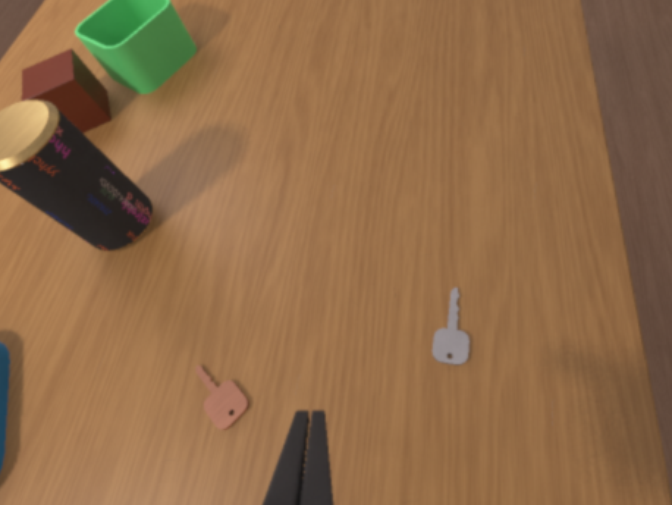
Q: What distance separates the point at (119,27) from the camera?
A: about 511 millimetres
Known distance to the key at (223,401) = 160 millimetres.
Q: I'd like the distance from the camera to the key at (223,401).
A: 160 millimetres
